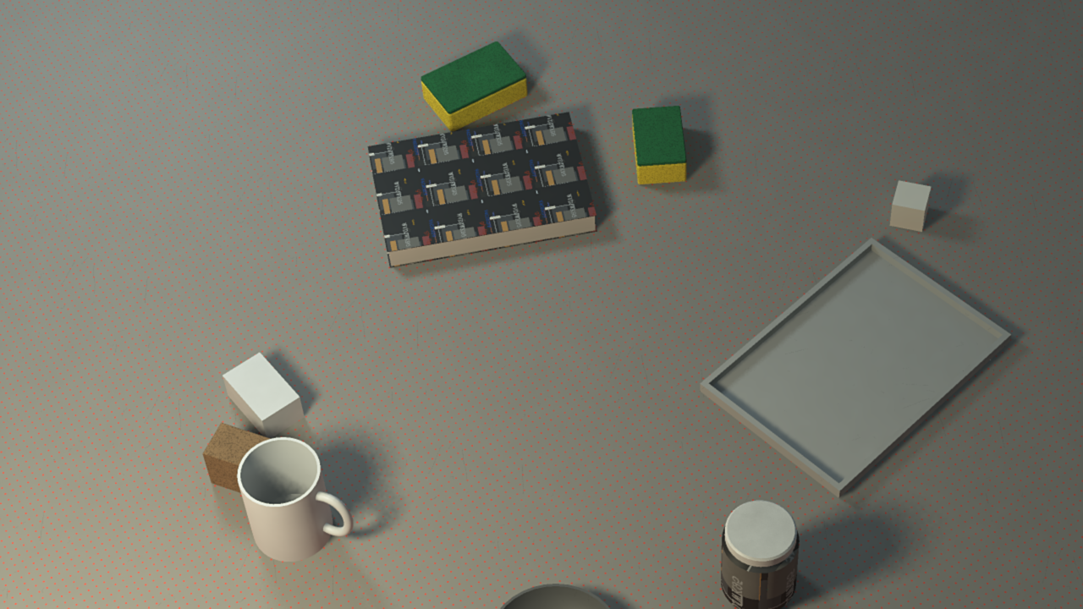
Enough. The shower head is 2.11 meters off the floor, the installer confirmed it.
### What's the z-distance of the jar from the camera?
2.26 meters

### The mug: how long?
0.13 meters

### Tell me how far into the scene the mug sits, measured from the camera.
2.44 meters

